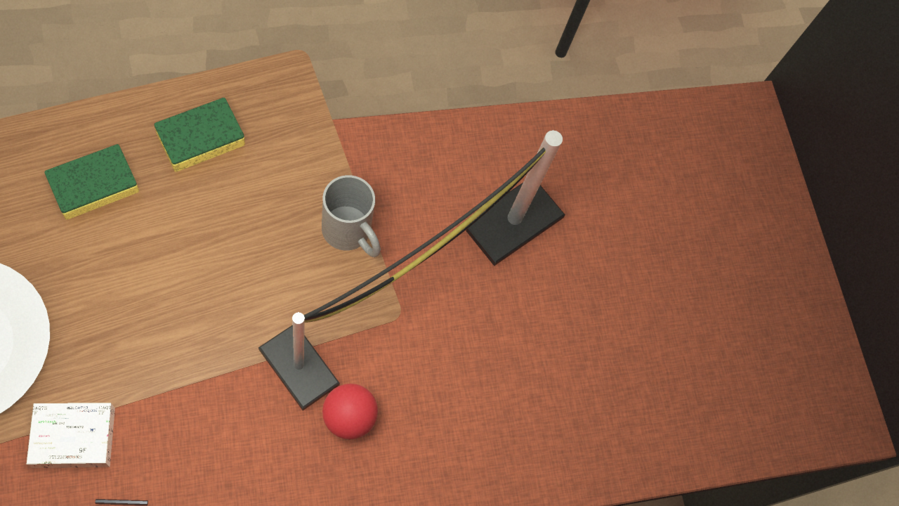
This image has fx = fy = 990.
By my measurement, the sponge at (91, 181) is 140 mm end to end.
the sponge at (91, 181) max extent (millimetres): 140
